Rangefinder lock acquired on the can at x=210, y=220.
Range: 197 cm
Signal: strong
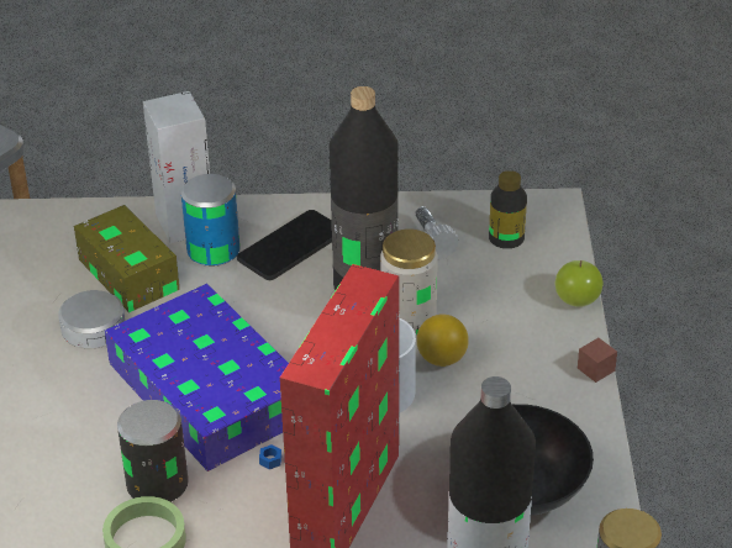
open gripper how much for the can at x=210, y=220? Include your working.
Depth = 197.0 cm (from the question)
Edges: (184, 222), (237, 218)
Size in the image = sqrt((237 - 184)^2 + (222 - 218)^2) = 53 px
Focal length: about 1700 px
Actual size = depth * size in the image / focal length = 197.0 * 53 / 1700 = 6.1 cm
